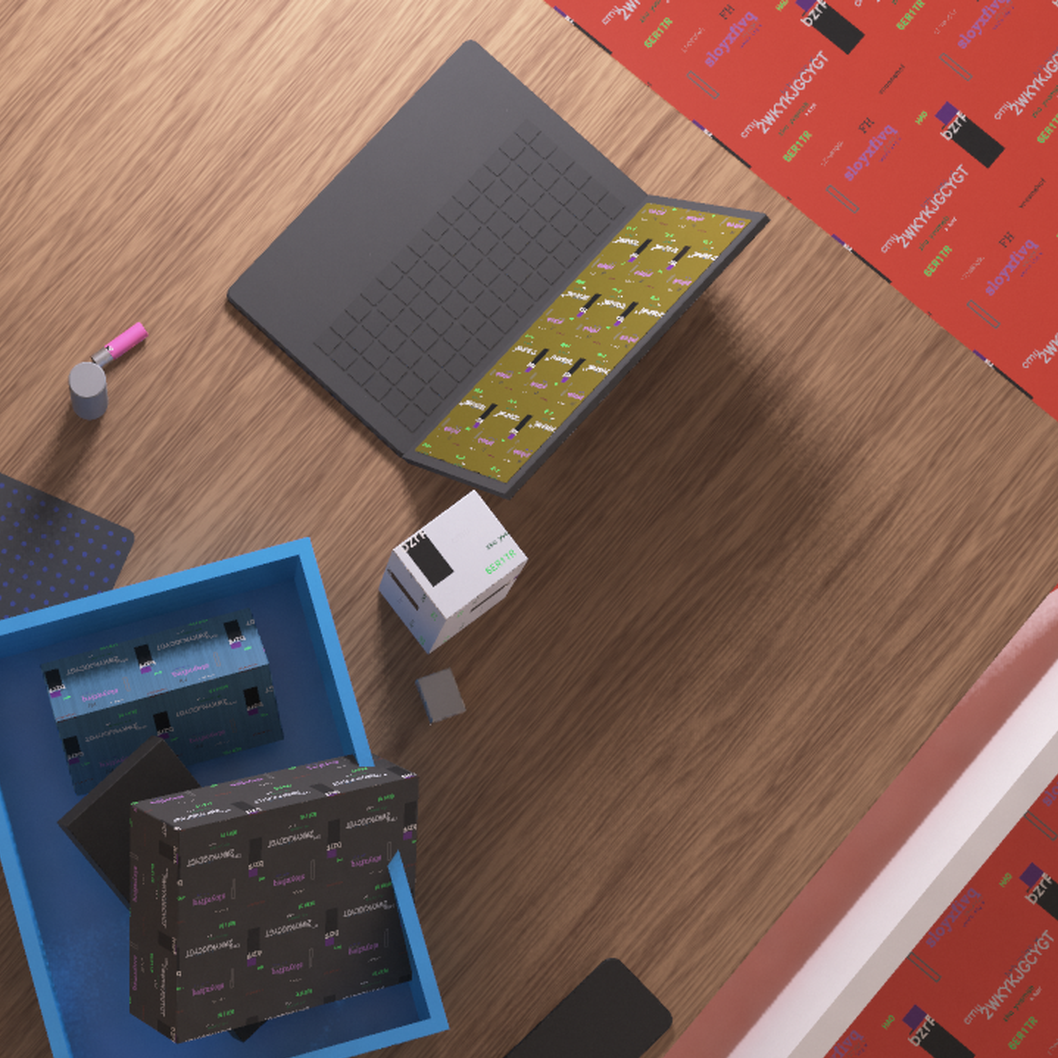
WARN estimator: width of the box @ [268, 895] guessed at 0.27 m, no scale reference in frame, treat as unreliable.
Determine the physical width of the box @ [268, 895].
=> 0.24 m.
